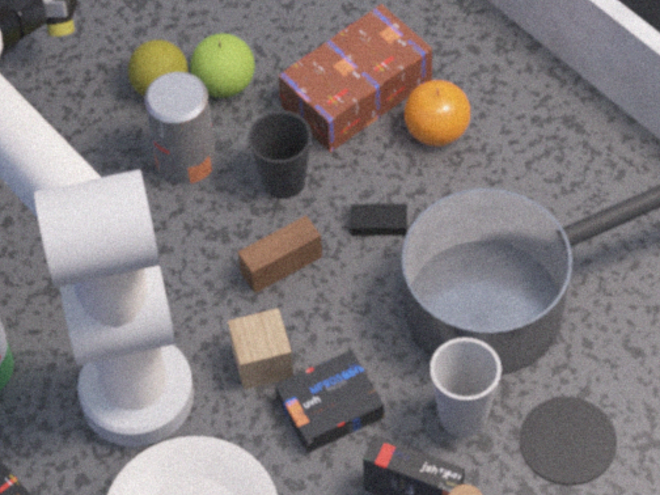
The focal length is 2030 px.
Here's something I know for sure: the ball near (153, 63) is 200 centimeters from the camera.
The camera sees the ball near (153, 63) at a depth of 200 centimeters.
